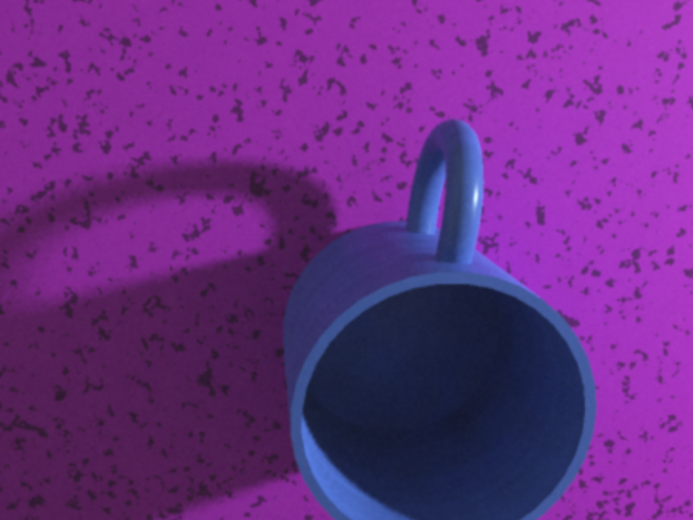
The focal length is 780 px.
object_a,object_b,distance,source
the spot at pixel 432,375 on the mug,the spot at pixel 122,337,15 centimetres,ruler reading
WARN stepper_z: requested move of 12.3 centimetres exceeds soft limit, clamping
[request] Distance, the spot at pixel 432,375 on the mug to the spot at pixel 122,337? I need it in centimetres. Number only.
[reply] 15
